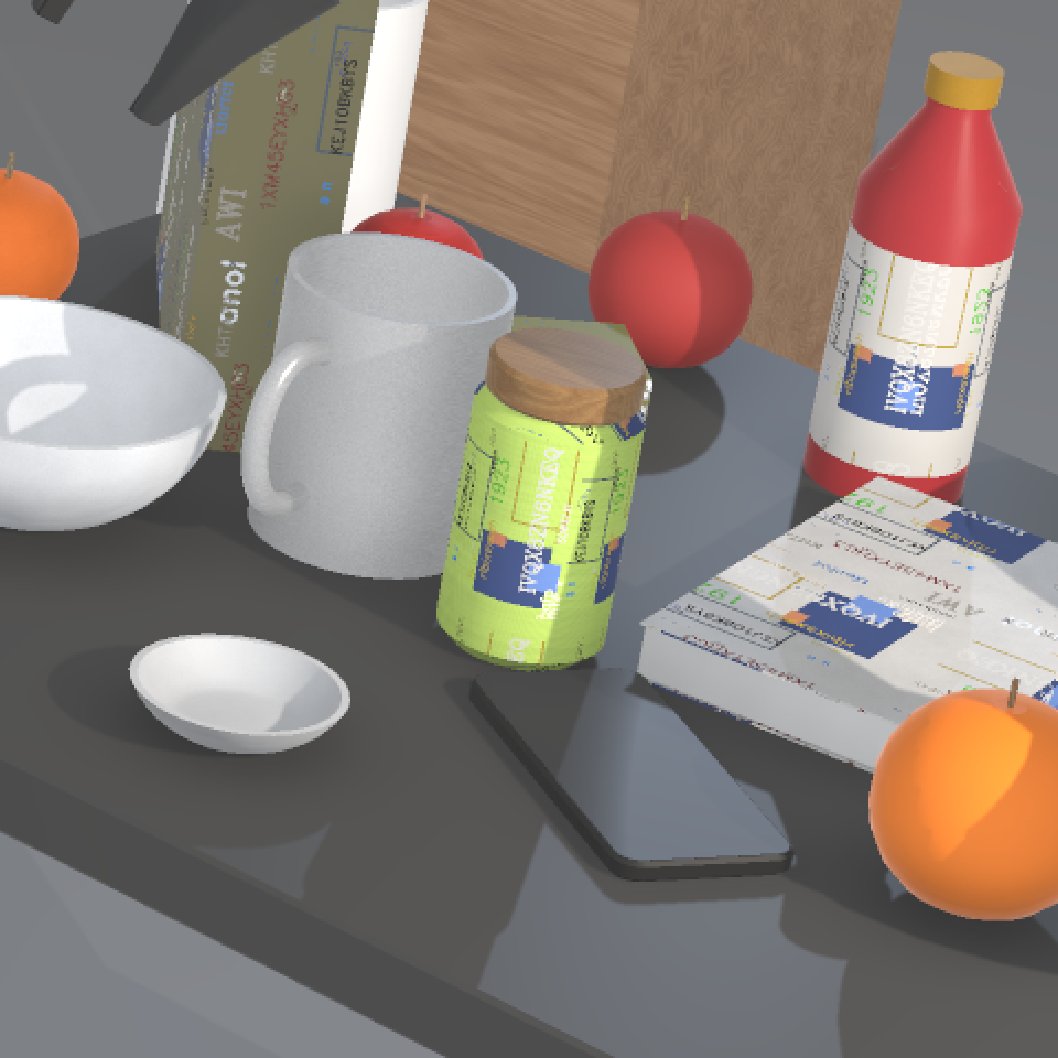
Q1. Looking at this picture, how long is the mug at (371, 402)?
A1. 0.14 metres

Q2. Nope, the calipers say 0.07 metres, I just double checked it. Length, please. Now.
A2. 0.07 metres

